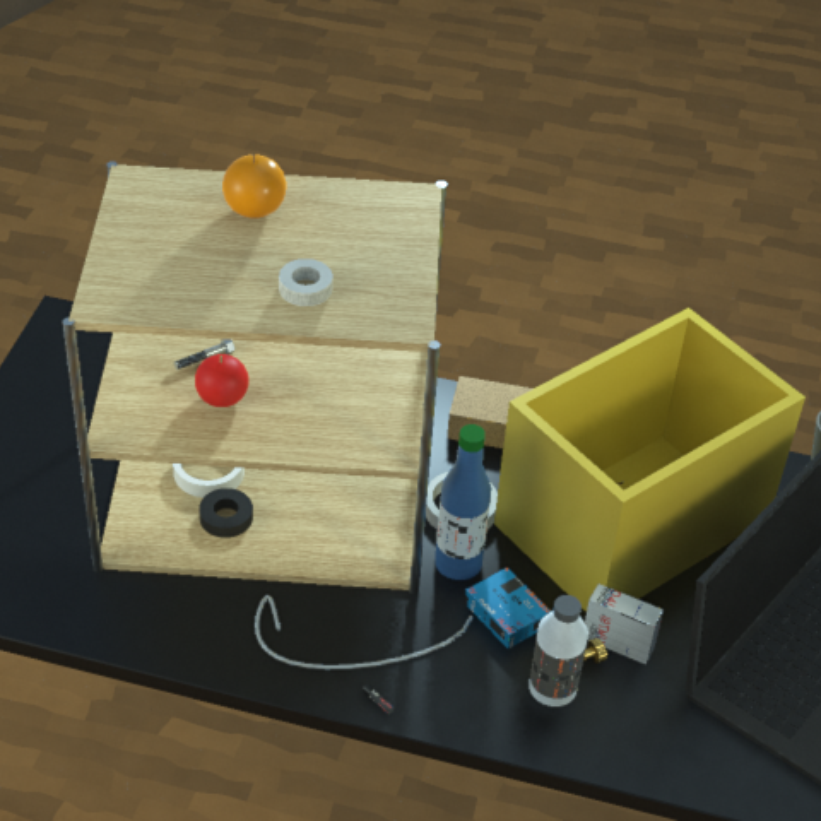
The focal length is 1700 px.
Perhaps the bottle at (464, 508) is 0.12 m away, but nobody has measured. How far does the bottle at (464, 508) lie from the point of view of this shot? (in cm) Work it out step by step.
True span ≈ 5.5 cm
Edge pixels: (442, 499), (488, 504)
Apparent span = sqrt((488 - 442)^2 + (504 - 499)^2) = 46 px
Distance from the camera = focal length * true span / apparent span = 1700 * 5.5 / 46 = 203.3 cm
